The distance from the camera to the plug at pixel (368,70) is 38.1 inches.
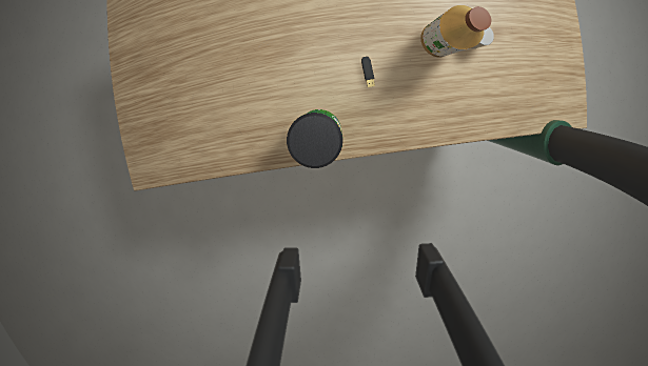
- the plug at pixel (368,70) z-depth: 38.1 inches
